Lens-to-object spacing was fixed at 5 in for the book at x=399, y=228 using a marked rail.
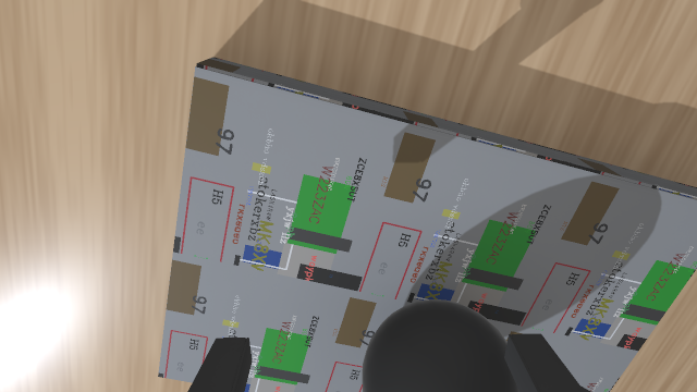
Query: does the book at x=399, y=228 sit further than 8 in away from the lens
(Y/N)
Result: N.
